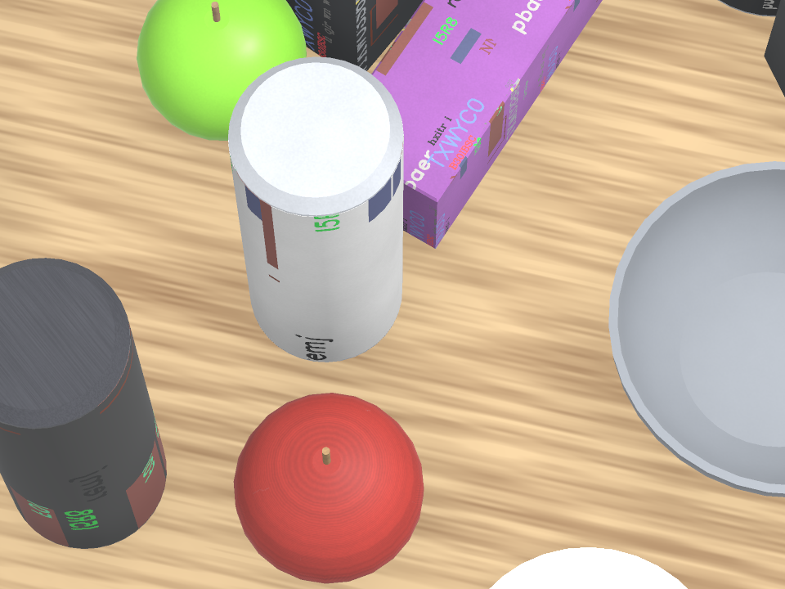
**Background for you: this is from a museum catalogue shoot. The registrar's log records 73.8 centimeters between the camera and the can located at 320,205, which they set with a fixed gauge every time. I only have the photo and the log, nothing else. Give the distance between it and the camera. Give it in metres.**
0.738

